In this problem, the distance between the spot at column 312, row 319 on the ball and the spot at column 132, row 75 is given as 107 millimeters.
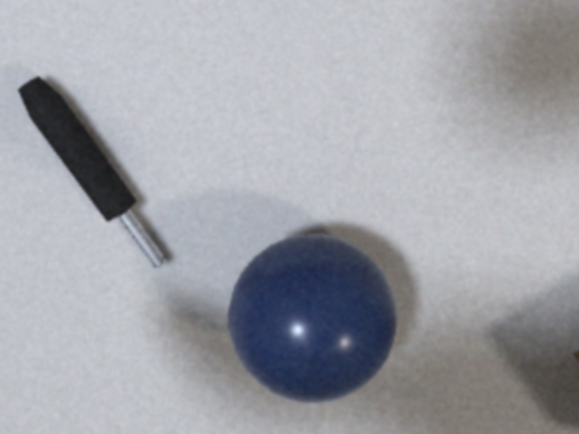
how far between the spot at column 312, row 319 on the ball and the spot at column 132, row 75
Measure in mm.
107 millimeters
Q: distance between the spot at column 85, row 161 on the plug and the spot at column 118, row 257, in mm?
43 millimeters
